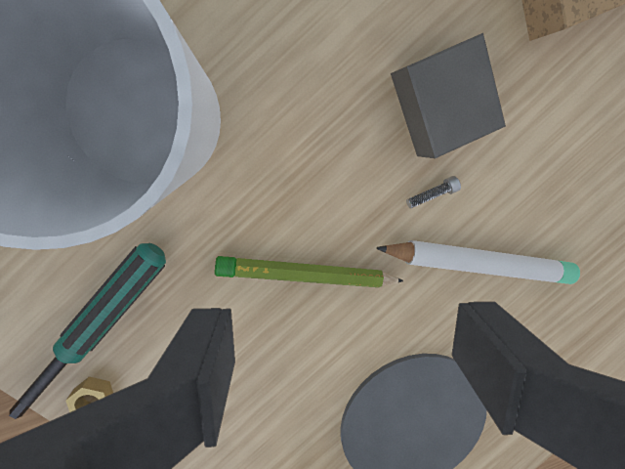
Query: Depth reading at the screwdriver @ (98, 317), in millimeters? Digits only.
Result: 186
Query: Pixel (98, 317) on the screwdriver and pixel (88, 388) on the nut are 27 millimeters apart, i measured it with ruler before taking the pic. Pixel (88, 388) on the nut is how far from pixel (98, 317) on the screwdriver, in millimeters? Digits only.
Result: 27
